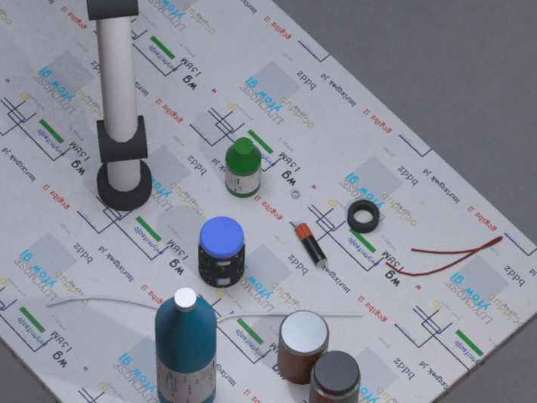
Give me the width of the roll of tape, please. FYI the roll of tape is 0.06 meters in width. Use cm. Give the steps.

Actual span ≈ 6.0 cm (from the question)
There's nothing to calculate: the width is 6.0 cm.
